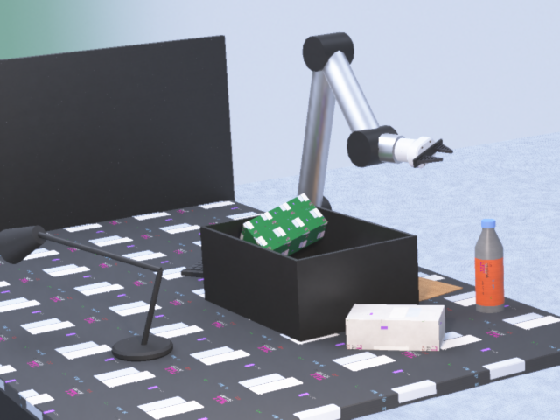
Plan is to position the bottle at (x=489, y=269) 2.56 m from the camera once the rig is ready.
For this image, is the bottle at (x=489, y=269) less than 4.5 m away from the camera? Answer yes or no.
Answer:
Yes
